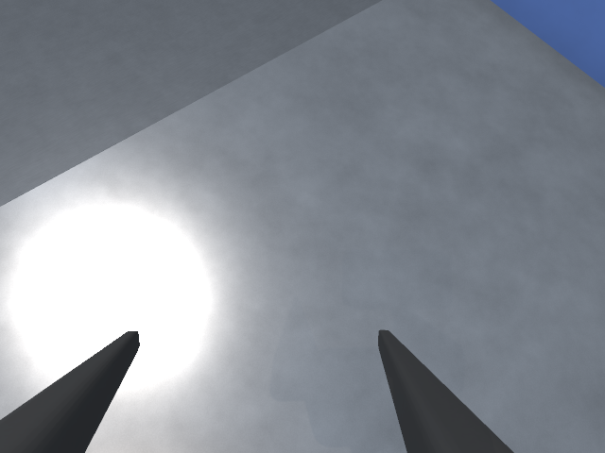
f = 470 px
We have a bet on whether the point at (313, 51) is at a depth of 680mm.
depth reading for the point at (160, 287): 392mm
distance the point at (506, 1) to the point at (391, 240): 398mm
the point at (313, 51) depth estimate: 541mm
